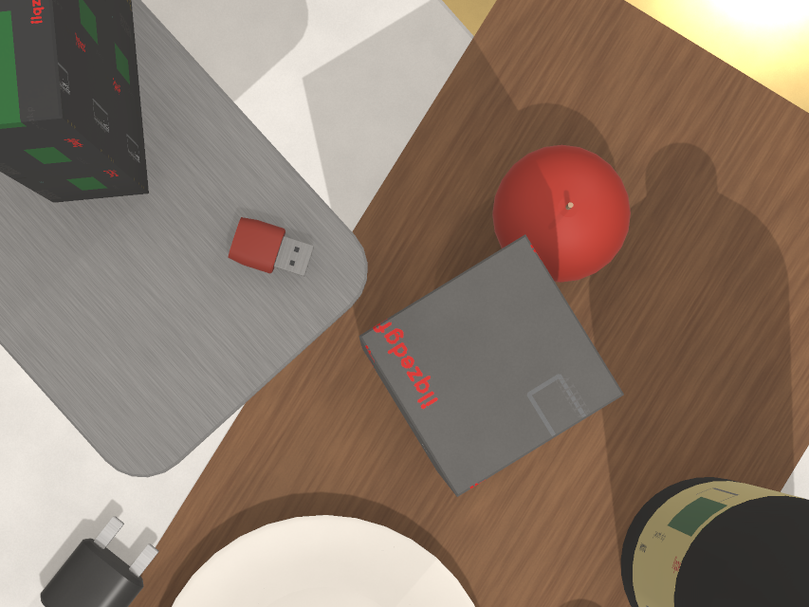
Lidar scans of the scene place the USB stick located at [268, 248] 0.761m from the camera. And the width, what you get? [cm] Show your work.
Depth = 76.1 cm, as given
Edge pixels: (264, 271), (278, 226)
Size in pixels = √((278 - 264)² + (271 - 226)²) = 47 px
Focal length ≈ 1750 px
True size = depth · size in pixels / focal length = 76.1 · 47 / 1750 = 2.0 cm
